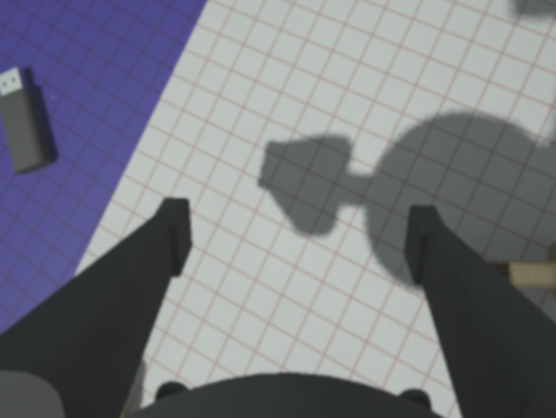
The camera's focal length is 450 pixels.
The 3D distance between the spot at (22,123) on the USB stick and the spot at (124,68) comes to 54mm.
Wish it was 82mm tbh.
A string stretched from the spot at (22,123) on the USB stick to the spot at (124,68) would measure 54mm.
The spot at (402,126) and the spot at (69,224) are 162mm apart.
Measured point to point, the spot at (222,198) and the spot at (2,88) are 125mm apart.
